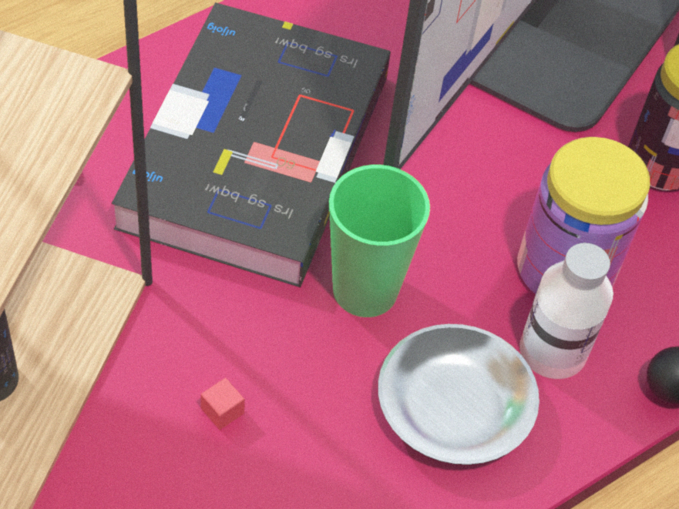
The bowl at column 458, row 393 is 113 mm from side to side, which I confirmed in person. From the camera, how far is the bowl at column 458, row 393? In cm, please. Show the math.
Real span ≈ 11.3 cm (as stated)
Opposite edges: (382, 366), (534, 421)
Span in pixels = sqrt((534 - 382)^2 + (421 - 366)^2) = 162 px
Focal length ≈ 1460 px
Depth = focal length * real span / span in pixels = 1460 * 11.3 / 162 = 101.8 cm
